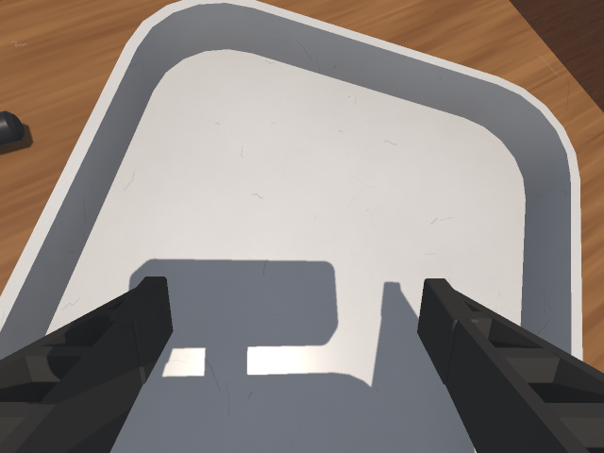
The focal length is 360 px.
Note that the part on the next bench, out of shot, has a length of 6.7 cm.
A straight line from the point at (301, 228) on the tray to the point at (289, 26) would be 8.4 cm long.
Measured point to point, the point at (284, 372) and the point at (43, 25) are 18.1 cm apart.
